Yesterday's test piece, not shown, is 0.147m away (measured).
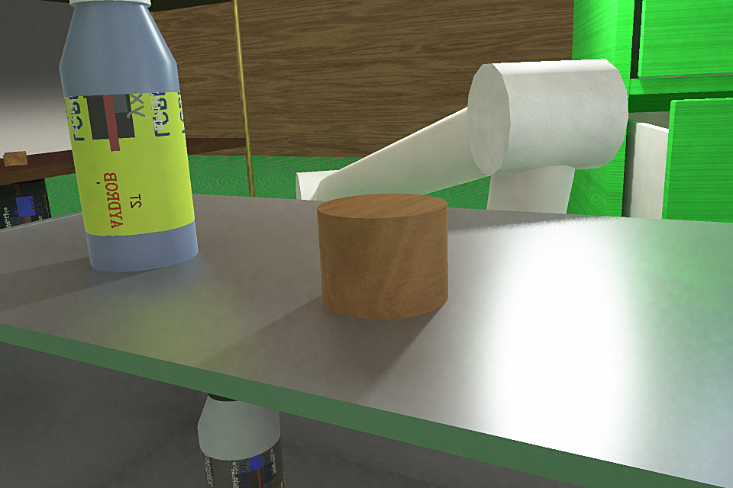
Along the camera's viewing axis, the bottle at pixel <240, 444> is 0.319m out.
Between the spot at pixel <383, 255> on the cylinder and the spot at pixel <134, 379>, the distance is 0.311m.
